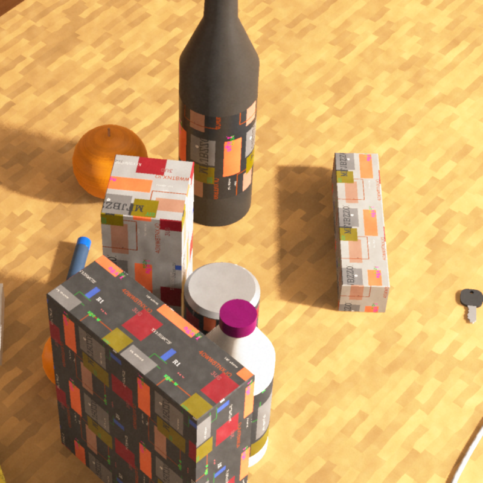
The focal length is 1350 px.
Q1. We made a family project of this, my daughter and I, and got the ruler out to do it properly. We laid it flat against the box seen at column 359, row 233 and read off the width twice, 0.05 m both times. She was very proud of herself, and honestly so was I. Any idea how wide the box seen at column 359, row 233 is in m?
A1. 0.05

